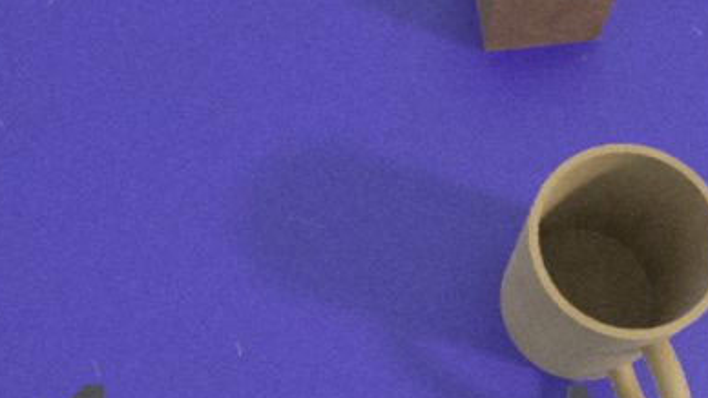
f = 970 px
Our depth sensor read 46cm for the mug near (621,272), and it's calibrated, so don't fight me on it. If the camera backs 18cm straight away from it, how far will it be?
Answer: 64cm.
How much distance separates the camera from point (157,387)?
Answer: 45.9cm.
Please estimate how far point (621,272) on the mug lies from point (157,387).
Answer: 22.3cm.
